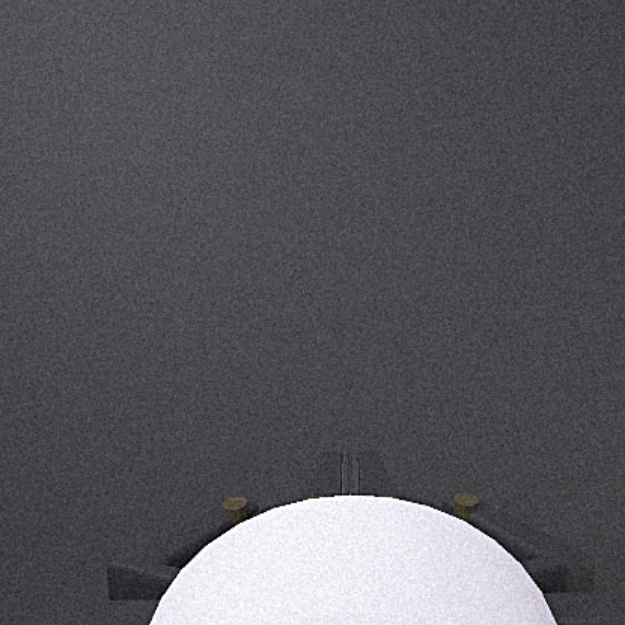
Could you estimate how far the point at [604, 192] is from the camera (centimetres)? 21.7cm.
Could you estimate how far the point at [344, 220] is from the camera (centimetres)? 20.7cm.
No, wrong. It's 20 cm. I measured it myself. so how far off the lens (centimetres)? 20cm.
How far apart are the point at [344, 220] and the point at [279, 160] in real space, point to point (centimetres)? 3.1cm.
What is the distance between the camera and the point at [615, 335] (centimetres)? 20.6cm.
